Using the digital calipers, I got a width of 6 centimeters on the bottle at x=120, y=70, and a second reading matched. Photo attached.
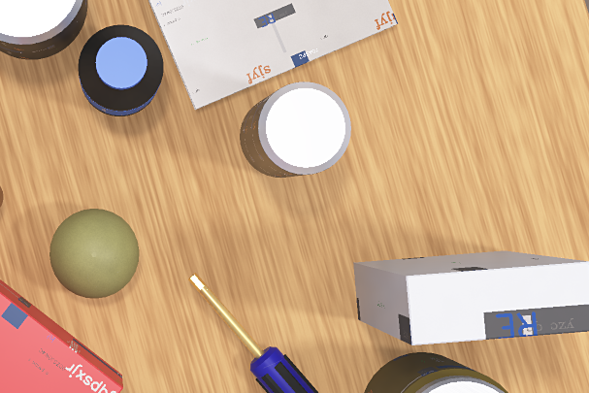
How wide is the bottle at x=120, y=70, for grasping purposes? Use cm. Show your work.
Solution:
Actual span ≈ 6.0 cm (your figure)
There's nothing to calculate: the width is 6.0 cm.
